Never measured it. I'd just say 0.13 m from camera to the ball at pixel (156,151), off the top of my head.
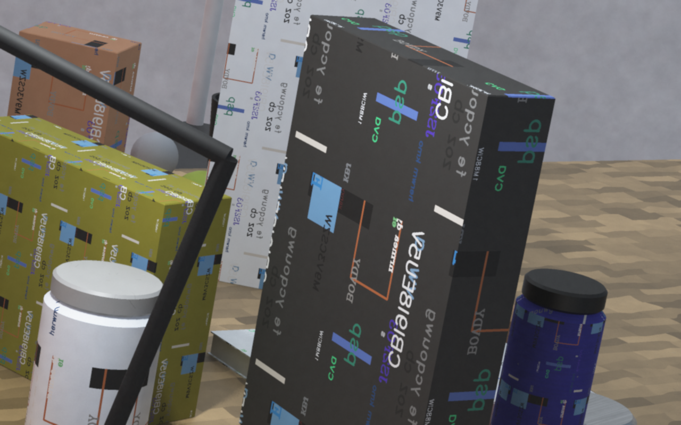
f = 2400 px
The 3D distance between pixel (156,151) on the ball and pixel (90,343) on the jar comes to 0.77 m.
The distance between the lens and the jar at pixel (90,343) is 1.53 m.
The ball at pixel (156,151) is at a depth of 2.29 m.
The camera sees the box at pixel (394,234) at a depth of 1.55 m.
